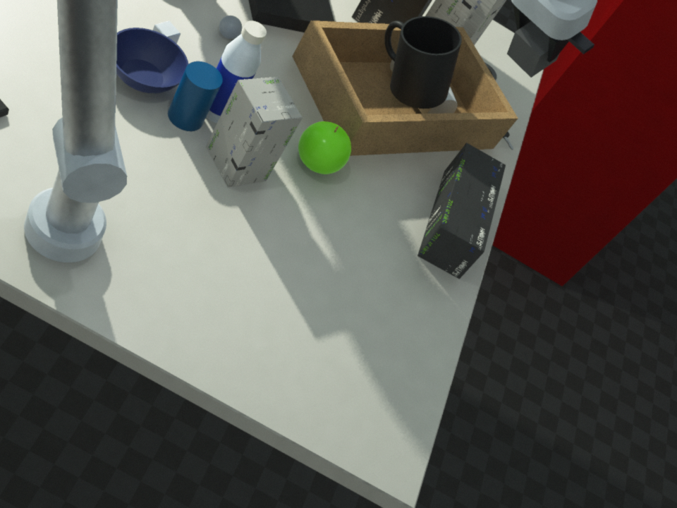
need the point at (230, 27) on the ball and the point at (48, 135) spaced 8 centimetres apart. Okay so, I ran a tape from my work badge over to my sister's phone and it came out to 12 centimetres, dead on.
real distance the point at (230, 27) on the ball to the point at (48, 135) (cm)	36
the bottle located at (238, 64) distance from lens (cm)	127
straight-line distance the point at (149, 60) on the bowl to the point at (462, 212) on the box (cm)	49
